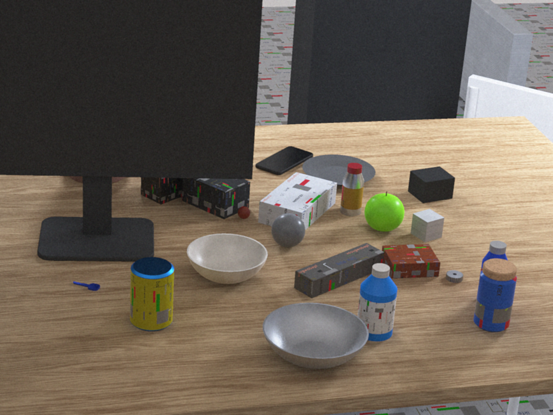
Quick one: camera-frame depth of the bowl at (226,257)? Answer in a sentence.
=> The bowl at (226,257) sits about 2.49 m away.
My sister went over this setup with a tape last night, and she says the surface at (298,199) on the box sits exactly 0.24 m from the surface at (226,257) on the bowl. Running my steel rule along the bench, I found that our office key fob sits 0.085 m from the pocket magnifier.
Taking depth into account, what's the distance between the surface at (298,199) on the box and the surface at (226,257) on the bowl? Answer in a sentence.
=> No need to estimate: it's 0.24 m.
